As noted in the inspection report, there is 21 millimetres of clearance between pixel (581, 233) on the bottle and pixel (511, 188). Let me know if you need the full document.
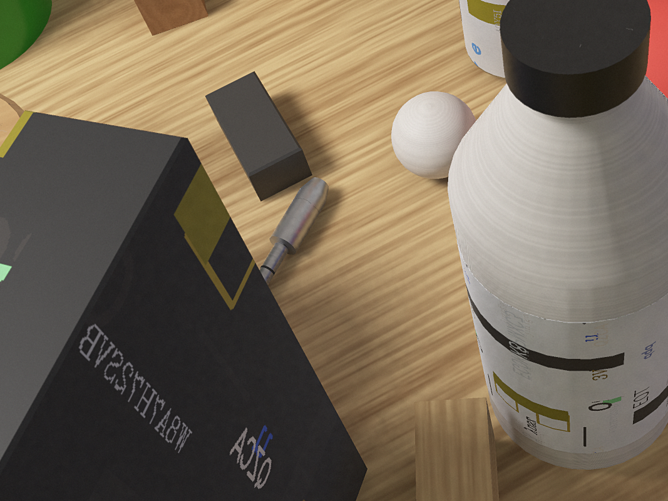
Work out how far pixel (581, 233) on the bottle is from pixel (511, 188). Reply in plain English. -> From pixel (581, 233) on the bottle to pixel (511, 188) it is 21 millimetres.
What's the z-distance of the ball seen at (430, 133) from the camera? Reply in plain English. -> The camera depth at the ball seen at (430, 133) is 413 millimetres.
